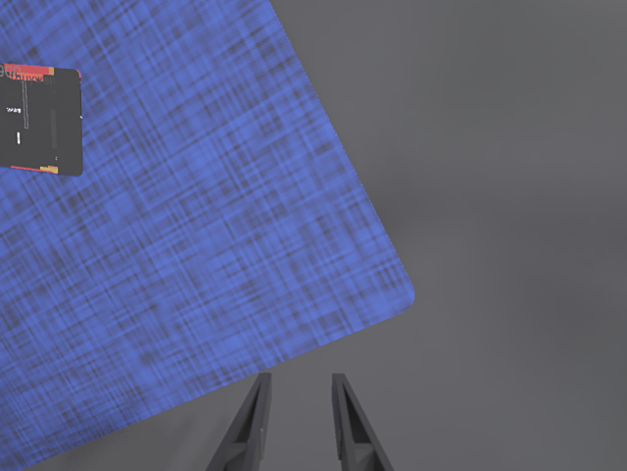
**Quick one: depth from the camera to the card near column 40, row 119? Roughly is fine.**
About 21 centimetres from the camera.

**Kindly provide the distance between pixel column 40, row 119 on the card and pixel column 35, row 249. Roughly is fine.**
Estimated: 7 centimetres.

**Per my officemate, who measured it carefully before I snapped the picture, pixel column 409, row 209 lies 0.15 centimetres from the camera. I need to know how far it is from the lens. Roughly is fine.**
About 19 centimetres, going by the photo. Is 0.15 centimetres a typo?

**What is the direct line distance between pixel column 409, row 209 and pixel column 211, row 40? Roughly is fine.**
Around 12 centimetres.

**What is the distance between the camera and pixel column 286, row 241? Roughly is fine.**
Depth: 20 centimetres.

